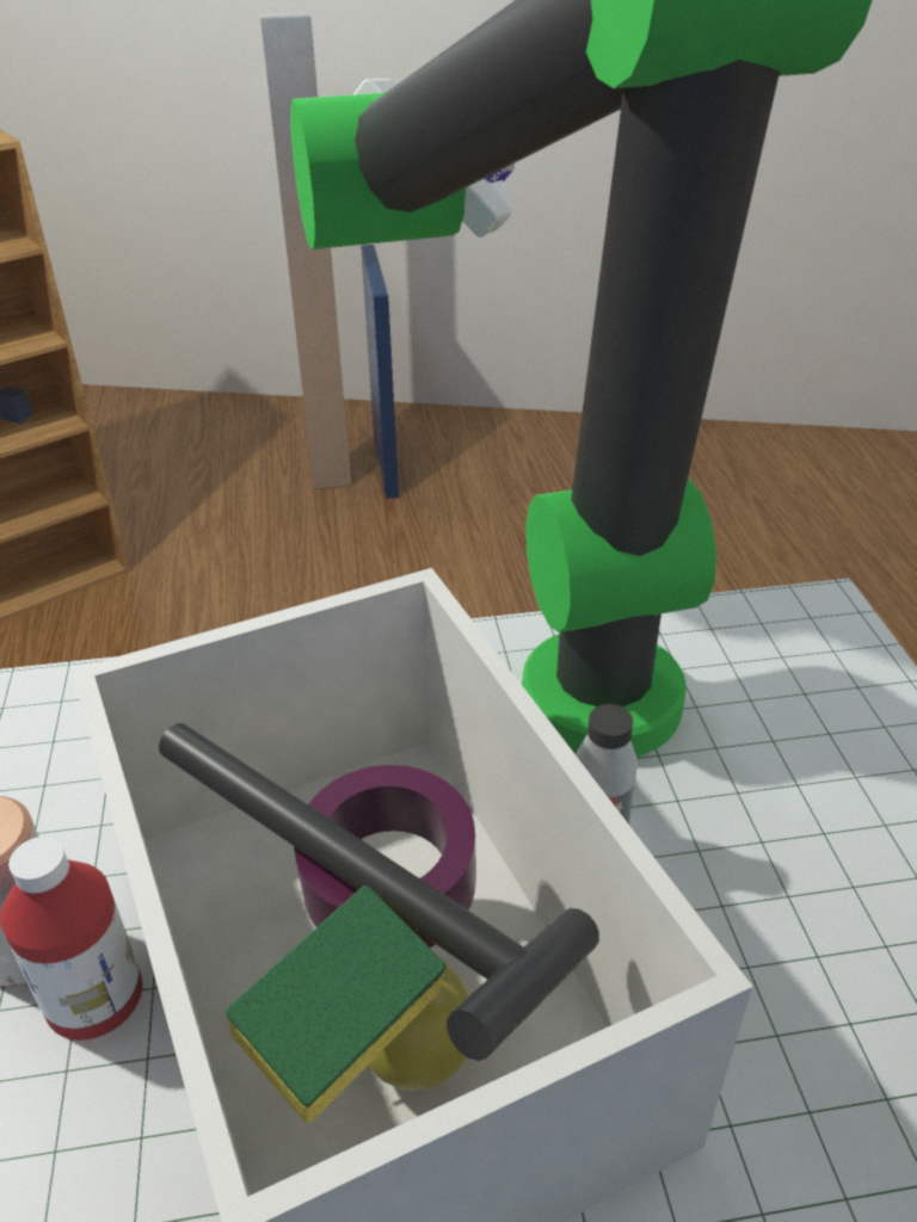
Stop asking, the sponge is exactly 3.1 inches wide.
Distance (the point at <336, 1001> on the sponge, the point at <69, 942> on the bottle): 8.1 inches
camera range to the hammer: 25.6 inches
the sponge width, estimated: 3.1 inches
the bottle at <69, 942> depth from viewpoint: 27 inches
